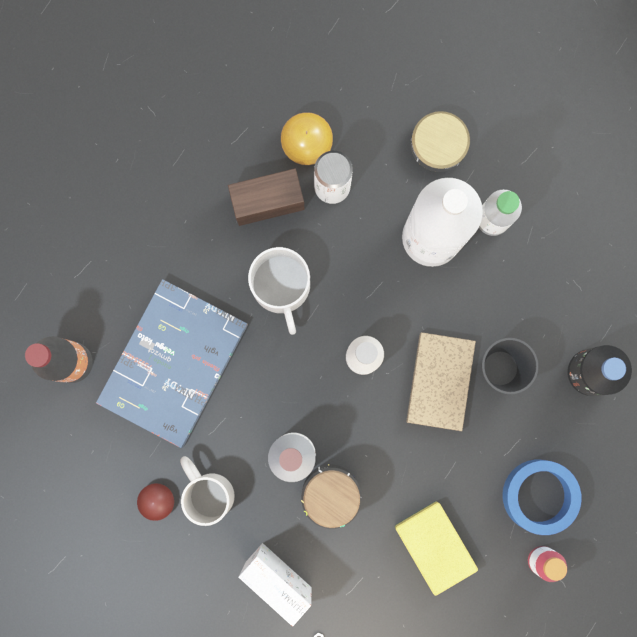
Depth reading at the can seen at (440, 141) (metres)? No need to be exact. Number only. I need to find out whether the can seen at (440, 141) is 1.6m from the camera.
1.8
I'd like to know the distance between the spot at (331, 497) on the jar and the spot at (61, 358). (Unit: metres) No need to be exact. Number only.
0.4
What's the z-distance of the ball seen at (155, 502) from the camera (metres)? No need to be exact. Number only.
1.7
